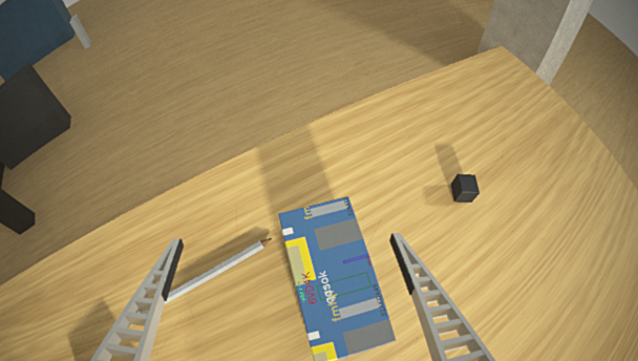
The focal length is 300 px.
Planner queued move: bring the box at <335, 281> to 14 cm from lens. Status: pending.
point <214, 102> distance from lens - 123.7 cm
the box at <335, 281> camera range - 18.1 cm
